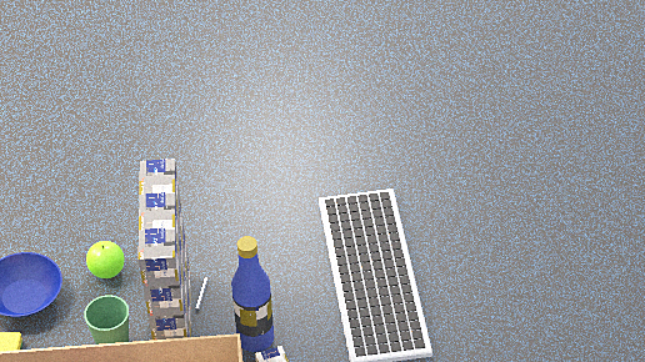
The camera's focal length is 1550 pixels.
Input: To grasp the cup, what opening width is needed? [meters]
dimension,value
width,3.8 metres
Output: It looks closer to 0.07 metres, so I'd double-check that 3.8 metres.
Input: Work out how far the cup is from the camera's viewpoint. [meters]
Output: 2.5 metres
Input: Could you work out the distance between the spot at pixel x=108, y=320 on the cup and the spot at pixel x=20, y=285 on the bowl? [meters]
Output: 0.19 metres
